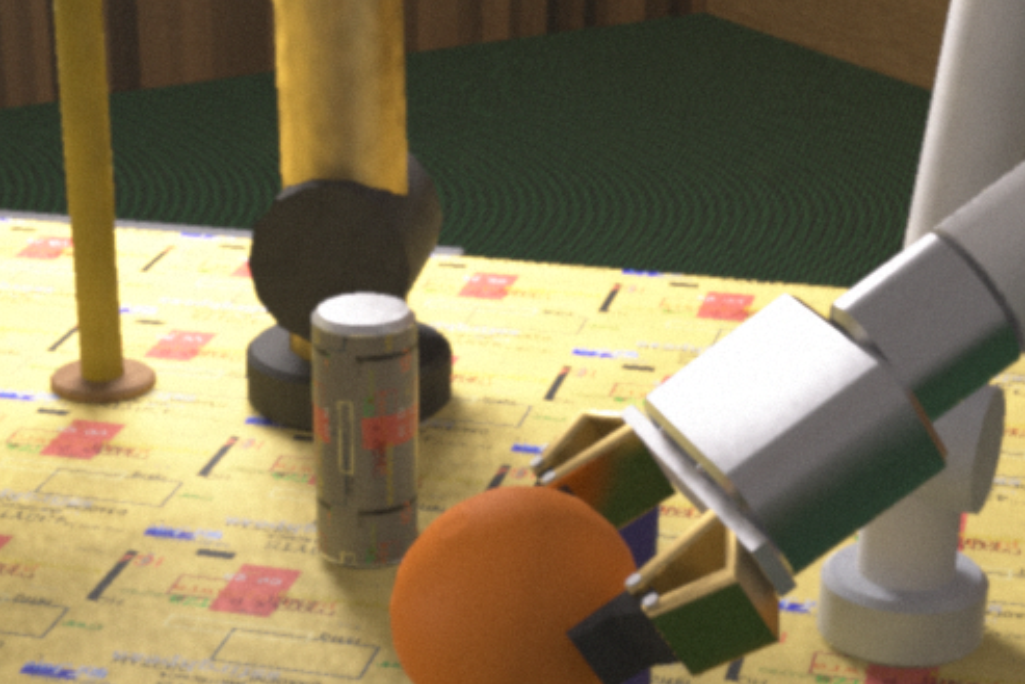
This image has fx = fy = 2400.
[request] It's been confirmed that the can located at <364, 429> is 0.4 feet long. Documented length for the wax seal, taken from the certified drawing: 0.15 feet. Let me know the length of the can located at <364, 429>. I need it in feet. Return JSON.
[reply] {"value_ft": 0.4}
